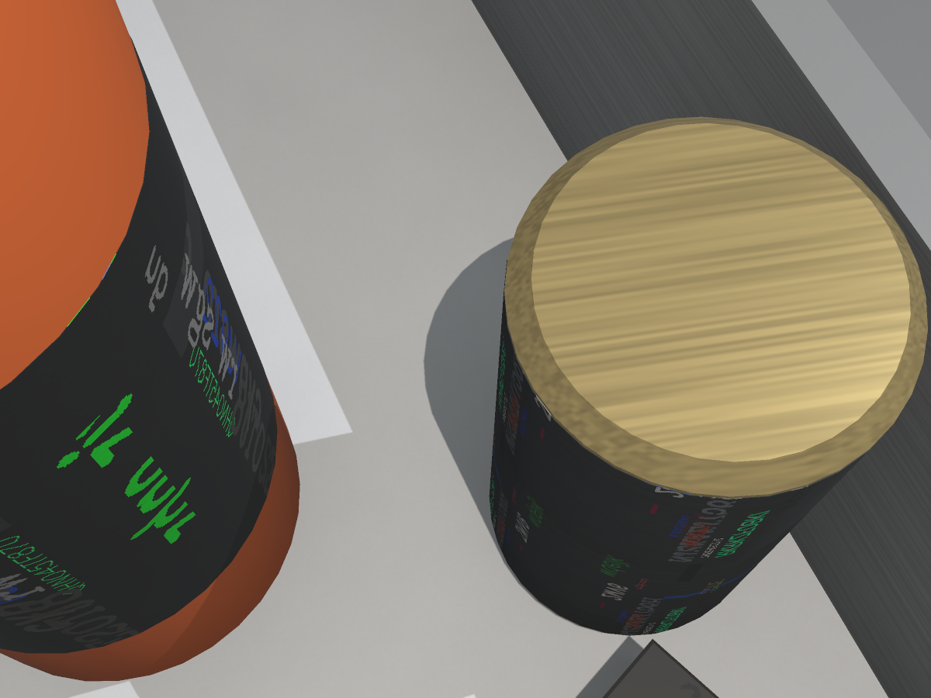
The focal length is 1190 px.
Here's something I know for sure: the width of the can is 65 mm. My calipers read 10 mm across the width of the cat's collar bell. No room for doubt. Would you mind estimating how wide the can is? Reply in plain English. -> 65 mm
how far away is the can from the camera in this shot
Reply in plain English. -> That's 176 mm.
